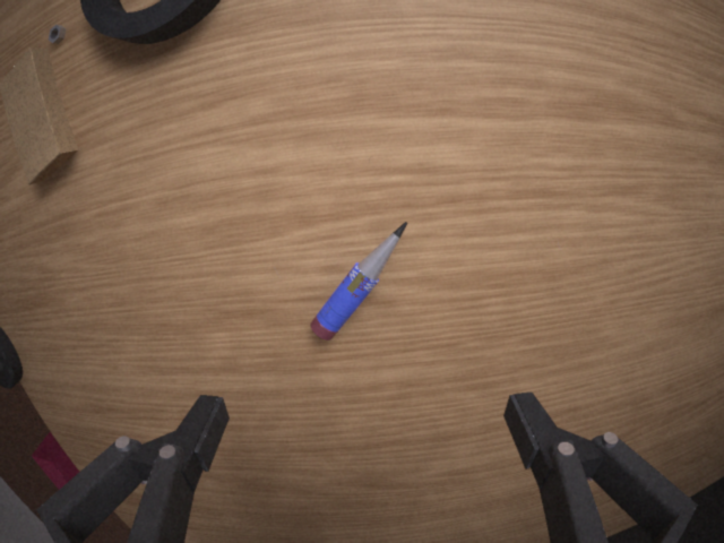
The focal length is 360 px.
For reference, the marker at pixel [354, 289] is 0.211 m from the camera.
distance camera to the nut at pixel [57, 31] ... 0.153 m
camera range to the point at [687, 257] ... 0.22 m
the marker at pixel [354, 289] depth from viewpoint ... 0.211 m
